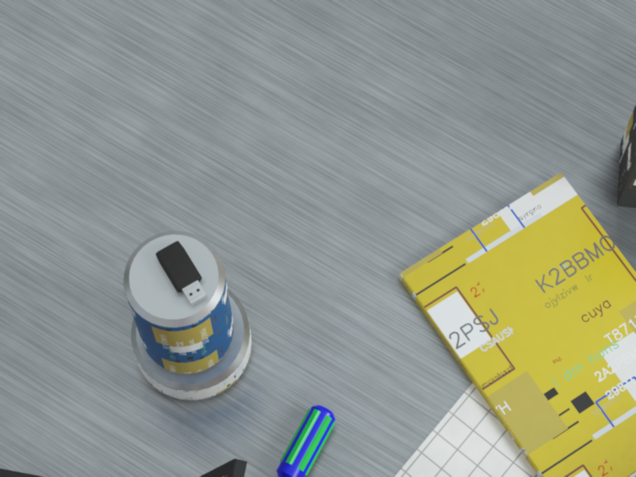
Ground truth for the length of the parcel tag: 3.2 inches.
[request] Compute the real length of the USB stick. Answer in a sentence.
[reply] The overall length of the USB stick works out to 1.7 inches.
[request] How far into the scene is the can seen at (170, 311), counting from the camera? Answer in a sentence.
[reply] Seen from the camera, the can seen at (170, 311) lies at a depth of 45.1 inches.
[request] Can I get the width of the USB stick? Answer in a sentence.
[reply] Measured across, the USB stick comes to 0.7 inches.
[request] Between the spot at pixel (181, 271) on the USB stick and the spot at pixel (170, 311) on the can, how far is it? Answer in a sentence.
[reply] The spot at pixel (170, 311) on the can and the spot at pixel (181, 271) on the USB stick are 1 inch apart.
